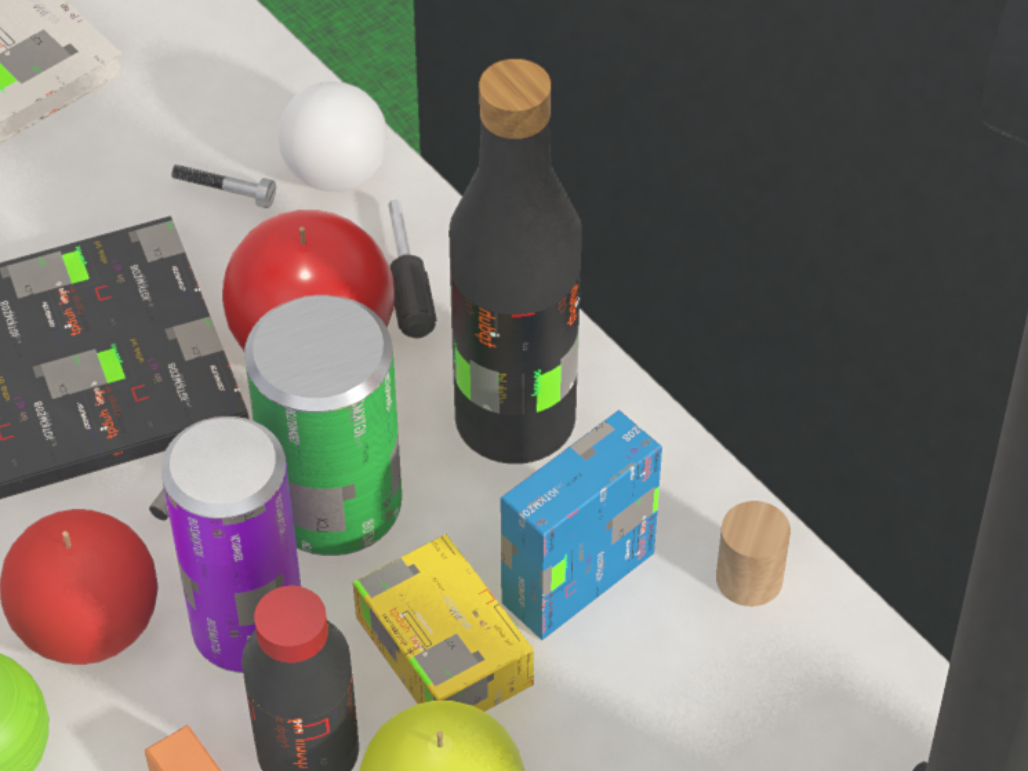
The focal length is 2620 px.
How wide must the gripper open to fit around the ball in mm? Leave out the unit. 55
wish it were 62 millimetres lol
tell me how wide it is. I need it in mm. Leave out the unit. 55
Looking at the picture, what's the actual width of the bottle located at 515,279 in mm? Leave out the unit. 58
